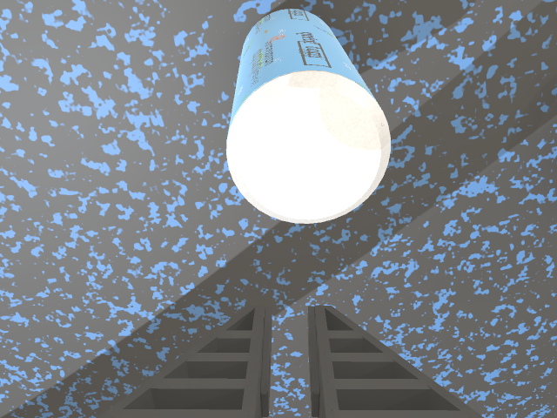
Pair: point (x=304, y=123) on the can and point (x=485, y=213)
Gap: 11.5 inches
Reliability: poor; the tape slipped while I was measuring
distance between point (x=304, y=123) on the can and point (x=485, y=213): 8.6 inches
